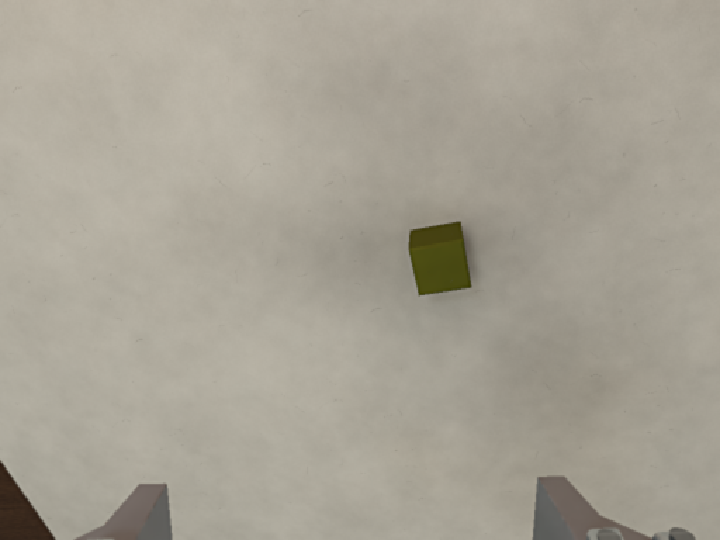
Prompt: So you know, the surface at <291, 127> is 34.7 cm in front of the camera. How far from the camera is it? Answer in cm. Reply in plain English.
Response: According to the information above, 34.7 centimeters.

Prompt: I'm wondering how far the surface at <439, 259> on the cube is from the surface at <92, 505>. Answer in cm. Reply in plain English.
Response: 49.9 centimeters

